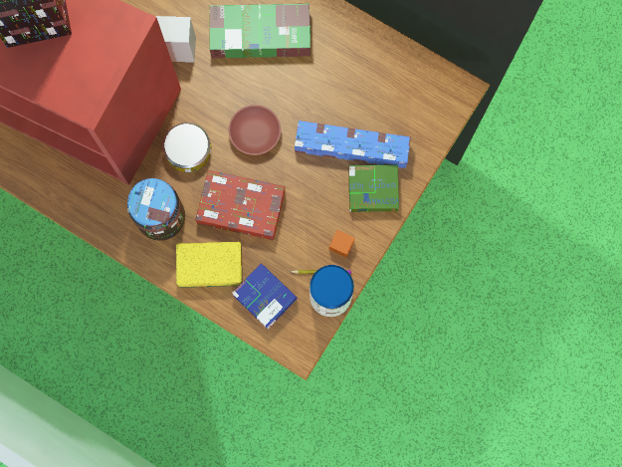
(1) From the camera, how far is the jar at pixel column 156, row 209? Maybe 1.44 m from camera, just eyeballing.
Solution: ~1.75 m
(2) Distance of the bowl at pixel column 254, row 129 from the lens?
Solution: ~1.89 m
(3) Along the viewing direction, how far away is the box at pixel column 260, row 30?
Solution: ~1.89 m
